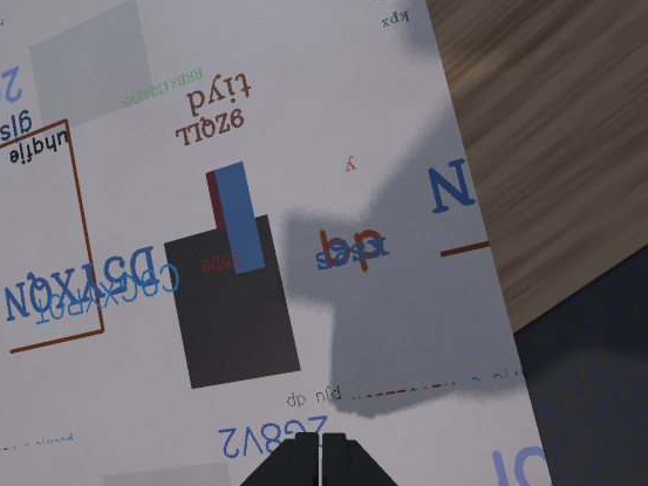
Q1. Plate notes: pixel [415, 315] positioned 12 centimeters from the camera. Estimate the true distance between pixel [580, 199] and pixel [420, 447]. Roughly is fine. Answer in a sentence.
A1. The direct distance between pixel [580, 199] and pixel [420, 447] works out to 8 centimeters.

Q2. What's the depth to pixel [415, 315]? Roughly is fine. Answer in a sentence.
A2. The range from the camera to pixel [415, 315] is 12 centimeters.

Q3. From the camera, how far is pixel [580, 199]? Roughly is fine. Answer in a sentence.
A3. In camera coordinates, pixel [580, 199] has a depth of 11 centimeters.

